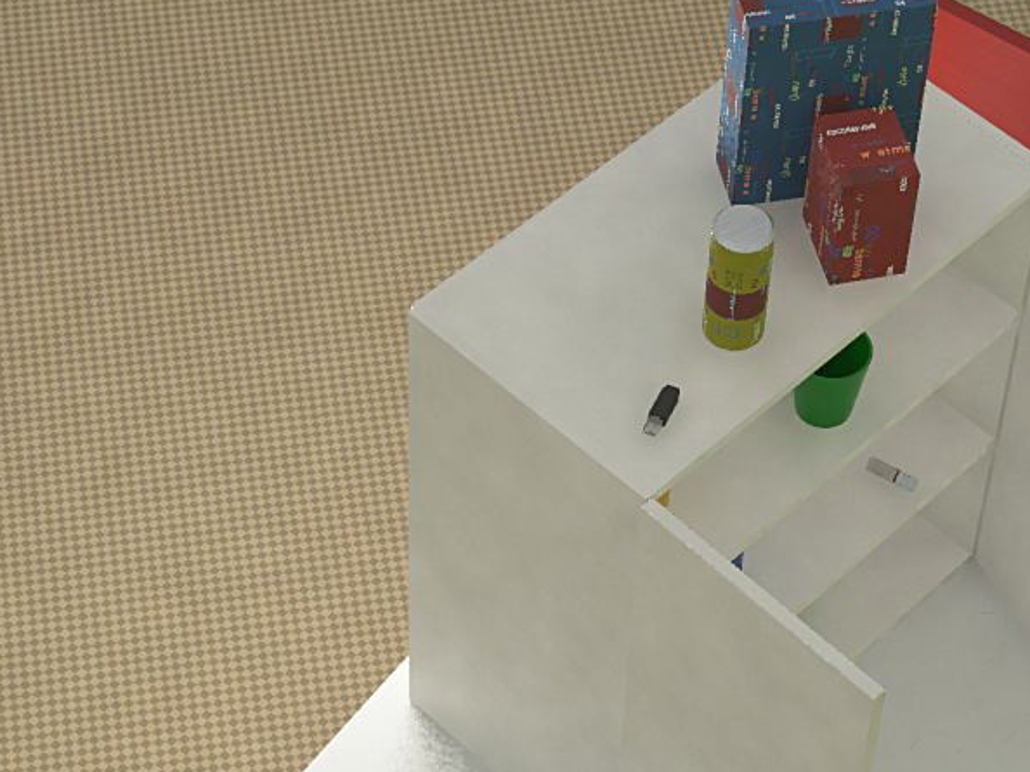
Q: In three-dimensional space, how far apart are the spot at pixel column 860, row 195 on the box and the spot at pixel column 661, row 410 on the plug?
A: 0.25 m.
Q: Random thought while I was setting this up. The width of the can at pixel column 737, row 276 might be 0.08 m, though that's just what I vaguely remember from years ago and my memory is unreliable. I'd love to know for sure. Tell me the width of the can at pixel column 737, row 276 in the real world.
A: 0.05 m.
